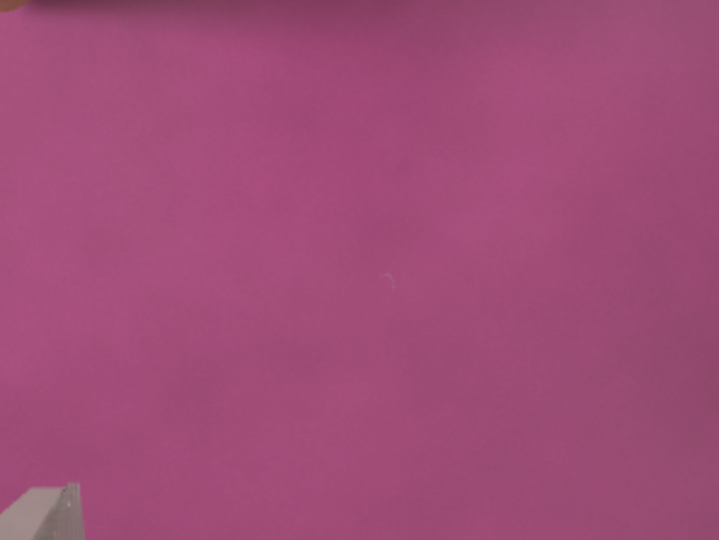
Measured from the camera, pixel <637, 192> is 15.8 cm away.
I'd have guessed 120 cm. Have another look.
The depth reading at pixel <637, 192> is 15.8 cm.
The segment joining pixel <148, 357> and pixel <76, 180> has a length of 4 cm.
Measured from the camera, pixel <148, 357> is 16.6 cm away.
